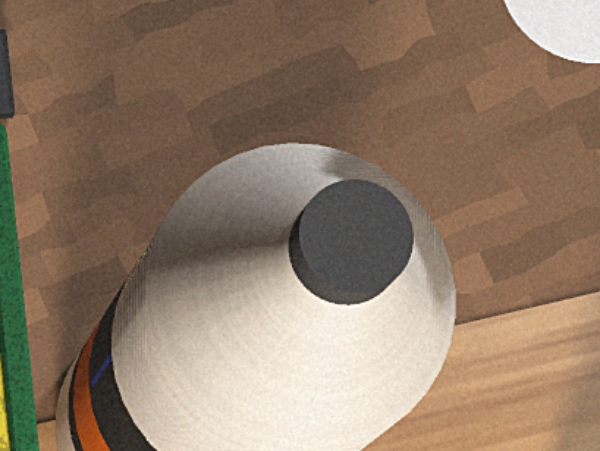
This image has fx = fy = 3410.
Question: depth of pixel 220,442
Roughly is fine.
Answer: 96cm

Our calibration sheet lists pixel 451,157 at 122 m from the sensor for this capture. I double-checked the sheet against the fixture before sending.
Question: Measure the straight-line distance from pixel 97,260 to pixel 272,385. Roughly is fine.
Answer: 27cm

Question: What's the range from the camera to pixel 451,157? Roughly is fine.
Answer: 122 m can't be right. It looks like about 122cm.

